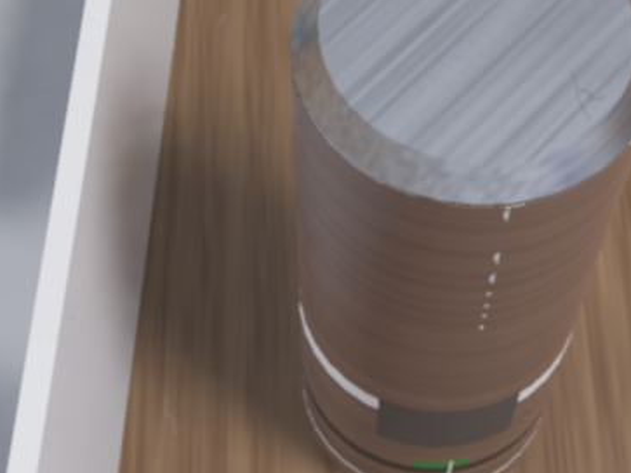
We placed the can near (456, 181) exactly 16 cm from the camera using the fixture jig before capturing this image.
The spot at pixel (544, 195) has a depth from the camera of 16 cm.
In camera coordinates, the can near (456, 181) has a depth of 16 cm.
